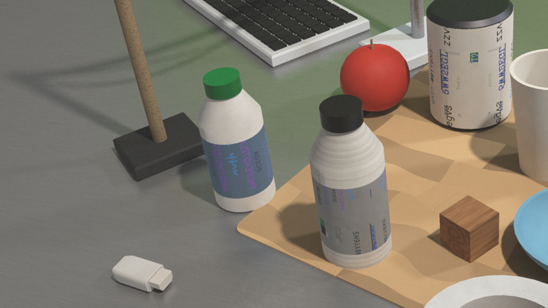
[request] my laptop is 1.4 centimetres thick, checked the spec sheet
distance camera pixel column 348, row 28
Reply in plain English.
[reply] Its depth is about 91.3 centimetres.
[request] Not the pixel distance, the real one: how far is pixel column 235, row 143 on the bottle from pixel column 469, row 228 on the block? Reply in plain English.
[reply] Somewhere around 19.4 centimetres.
